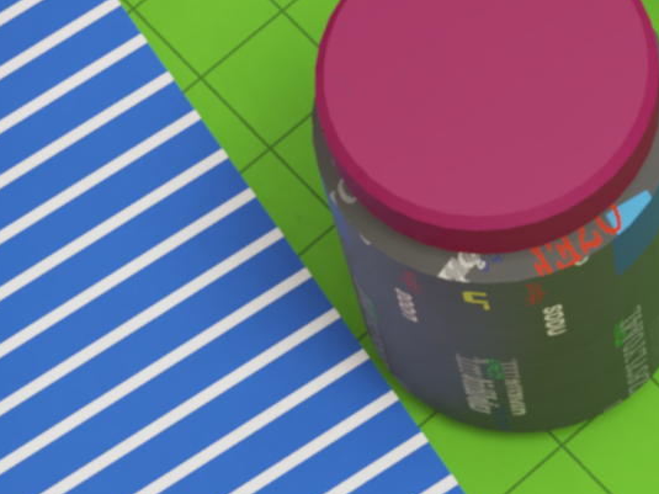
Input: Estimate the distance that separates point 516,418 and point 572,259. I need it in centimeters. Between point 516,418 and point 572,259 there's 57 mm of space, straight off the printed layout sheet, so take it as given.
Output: 5.7 centimeters.
